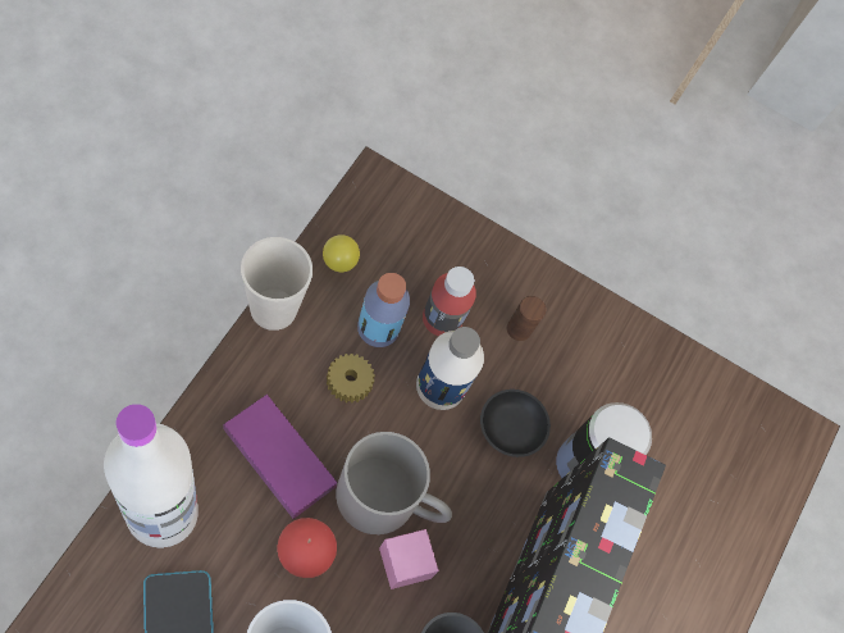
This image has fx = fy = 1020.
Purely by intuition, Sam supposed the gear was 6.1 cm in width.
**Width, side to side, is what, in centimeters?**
roughly 5.1 cm

